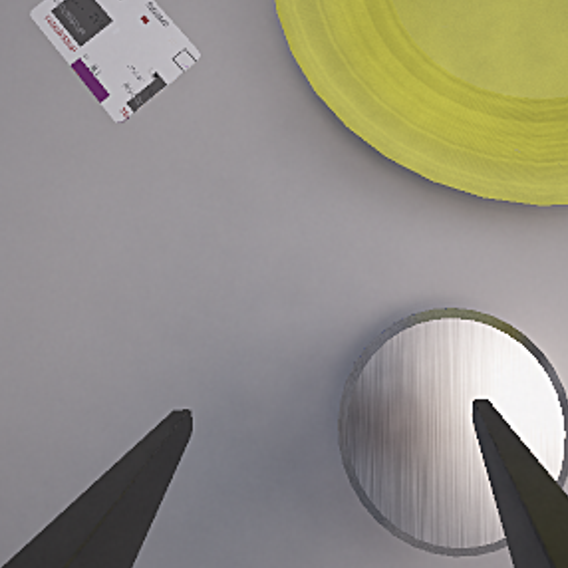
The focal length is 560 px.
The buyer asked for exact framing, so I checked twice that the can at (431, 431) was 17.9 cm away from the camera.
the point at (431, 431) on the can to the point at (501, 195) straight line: 8.5 cm
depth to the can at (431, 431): 17.9 cm
